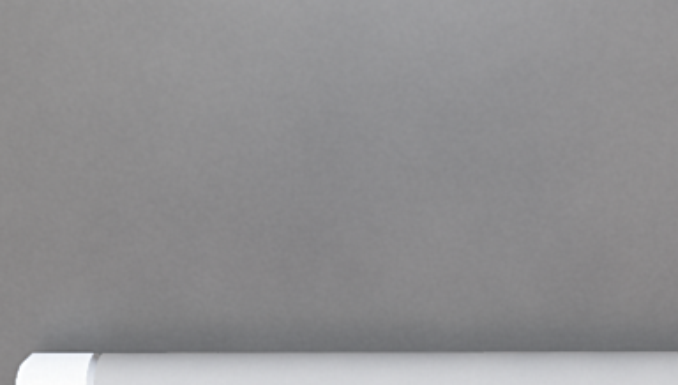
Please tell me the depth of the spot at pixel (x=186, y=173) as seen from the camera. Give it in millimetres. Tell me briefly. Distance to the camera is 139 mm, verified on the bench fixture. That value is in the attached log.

The spot at pixel (x=186, y=173) sits 139 mm from the camera.

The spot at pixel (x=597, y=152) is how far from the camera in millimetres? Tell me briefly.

The depth of the spot at pixel (x=597, y=152) is 134 mm.

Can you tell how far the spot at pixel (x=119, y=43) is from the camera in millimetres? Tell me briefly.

The z-distance from the camera to the spot at pixel (x=119, y=43) is 133 mm.

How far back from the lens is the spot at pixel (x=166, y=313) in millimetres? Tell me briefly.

The z-distance from the camera to the spot at pixel (x=166, y=313) is 147 mm.

